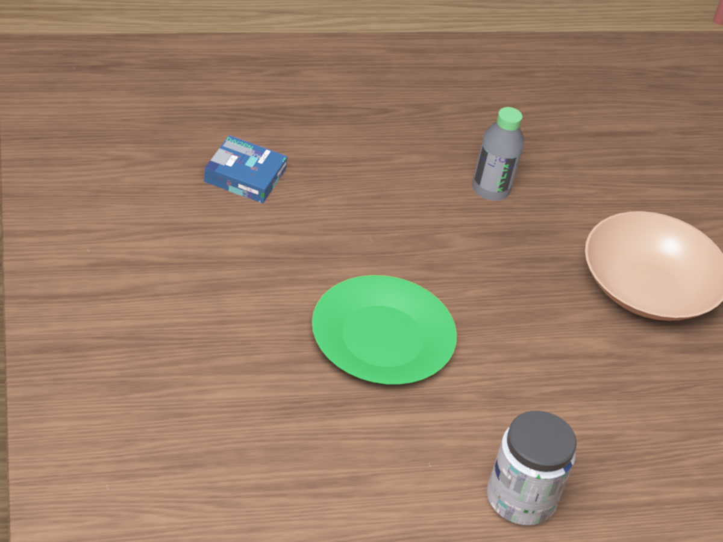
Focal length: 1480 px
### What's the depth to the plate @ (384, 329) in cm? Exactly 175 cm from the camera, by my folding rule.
175 cm.

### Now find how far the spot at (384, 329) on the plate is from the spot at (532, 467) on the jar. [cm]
31 cm.

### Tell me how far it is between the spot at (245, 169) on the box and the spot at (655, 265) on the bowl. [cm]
54 cm.

